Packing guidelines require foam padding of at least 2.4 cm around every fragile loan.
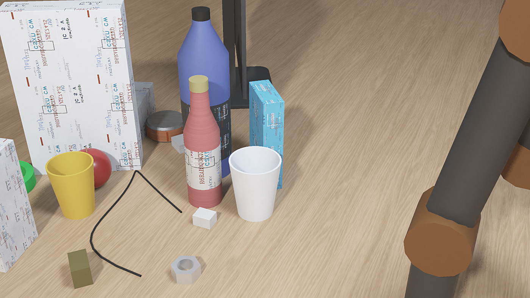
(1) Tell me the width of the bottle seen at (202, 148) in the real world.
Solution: 5.8 cm
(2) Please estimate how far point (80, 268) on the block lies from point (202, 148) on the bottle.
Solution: 26 cm
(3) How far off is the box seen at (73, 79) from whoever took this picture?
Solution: 97.5 cm
